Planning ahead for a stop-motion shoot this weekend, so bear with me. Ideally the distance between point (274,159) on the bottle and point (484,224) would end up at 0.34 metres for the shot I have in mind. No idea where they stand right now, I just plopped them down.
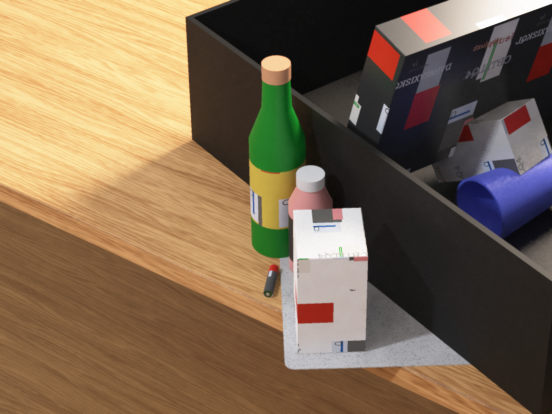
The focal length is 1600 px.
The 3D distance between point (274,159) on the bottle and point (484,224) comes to 0.27 metres.
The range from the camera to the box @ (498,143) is 1.74 metres.
